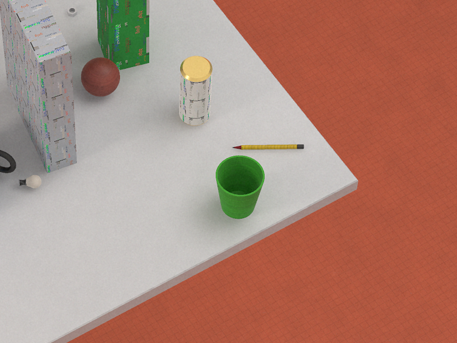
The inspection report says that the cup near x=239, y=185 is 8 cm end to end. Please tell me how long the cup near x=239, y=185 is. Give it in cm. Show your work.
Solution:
Actual size = 8.0 cm (as stated)
Answer: 8.0 cm
